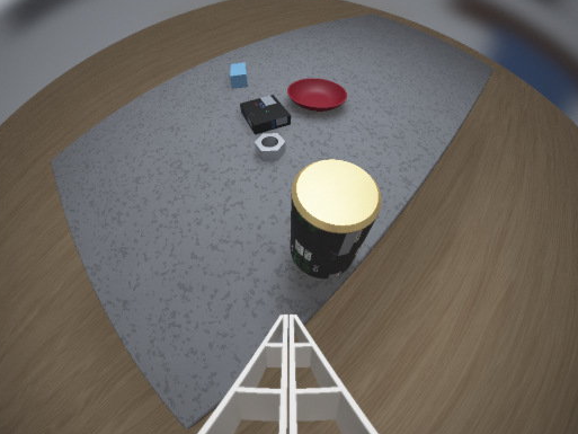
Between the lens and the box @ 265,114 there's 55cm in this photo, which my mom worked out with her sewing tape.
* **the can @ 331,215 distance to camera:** 26.2cm
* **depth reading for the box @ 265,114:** 55cm
